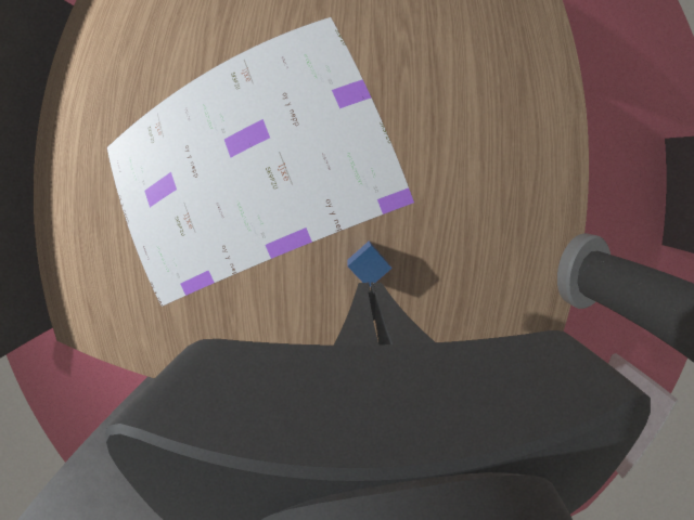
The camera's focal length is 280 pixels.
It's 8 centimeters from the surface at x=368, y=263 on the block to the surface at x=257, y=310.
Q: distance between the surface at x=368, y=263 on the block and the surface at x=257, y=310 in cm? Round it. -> 8 centimeters
